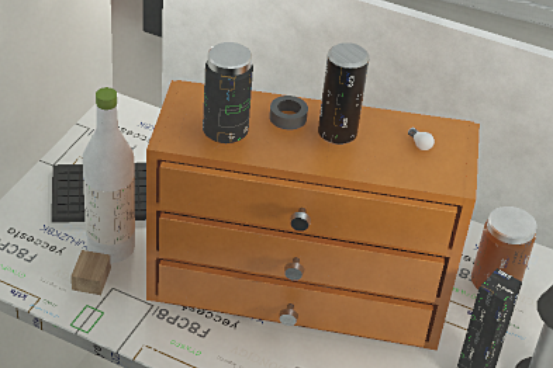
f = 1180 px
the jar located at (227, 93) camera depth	1.52 m
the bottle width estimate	0.07 m
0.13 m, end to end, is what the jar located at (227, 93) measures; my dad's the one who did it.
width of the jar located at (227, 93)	0.06 m
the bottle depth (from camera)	1.67 m
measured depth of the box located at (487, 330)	1.52 m
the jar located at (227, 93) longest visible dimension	0.13 m
